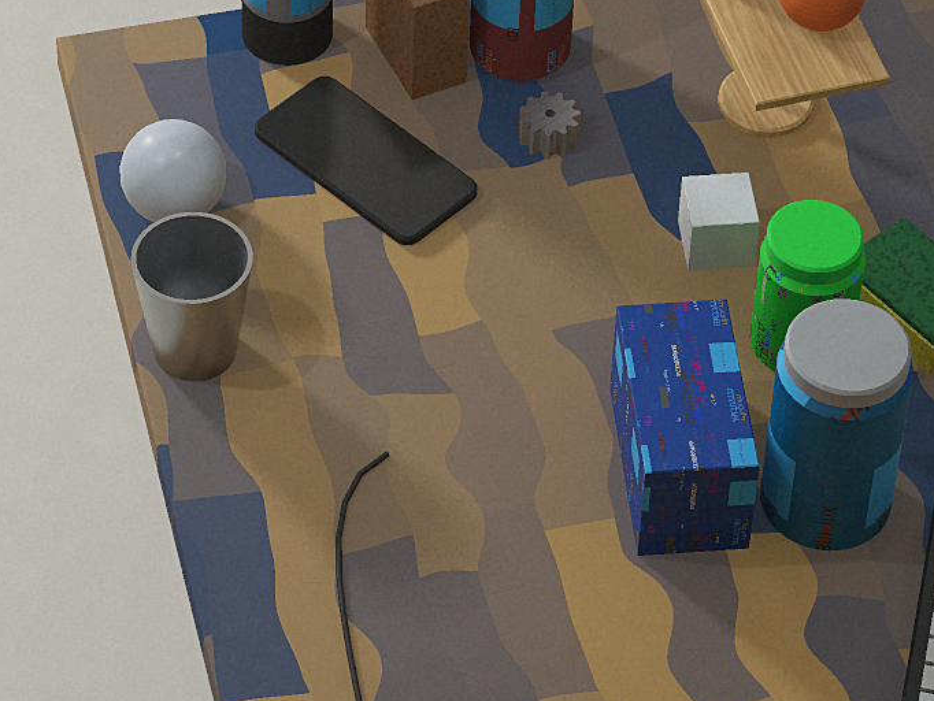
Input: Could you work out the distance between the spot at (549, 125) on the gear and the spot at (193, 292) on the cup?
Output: 27 centimeters.
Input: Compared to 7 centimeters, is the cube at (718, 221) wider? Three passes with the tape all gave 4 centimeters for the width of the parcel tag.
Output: Nope.
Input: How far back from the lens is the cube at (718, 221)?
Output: 248 centimeters.
